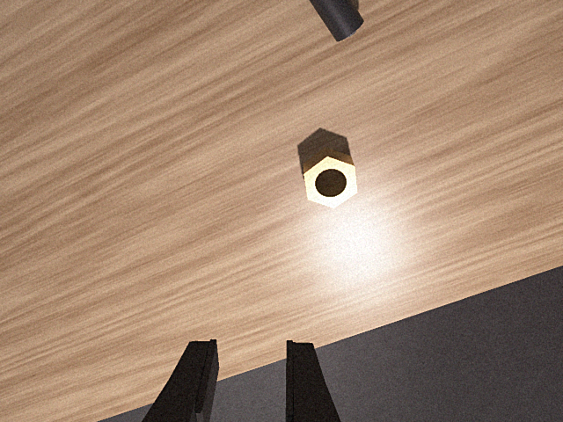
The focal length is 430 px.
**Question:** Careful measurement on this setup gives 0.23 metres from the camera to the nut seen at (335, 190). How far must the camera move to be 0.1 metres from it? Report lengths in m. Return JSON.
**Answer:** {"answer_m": 0.13}

